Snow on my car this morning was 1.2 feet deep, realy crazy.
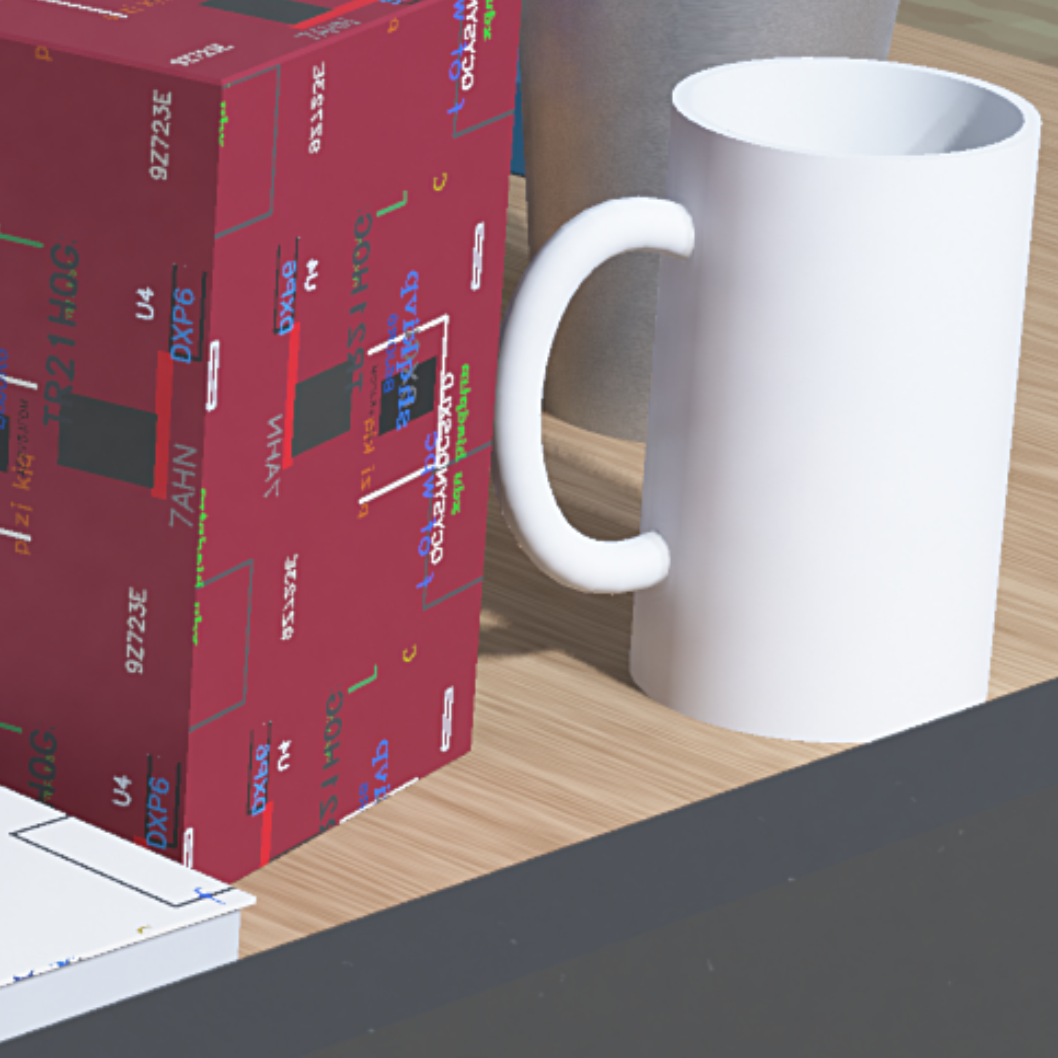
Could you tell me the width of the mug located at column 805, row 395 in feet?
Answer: 0.3 feet.
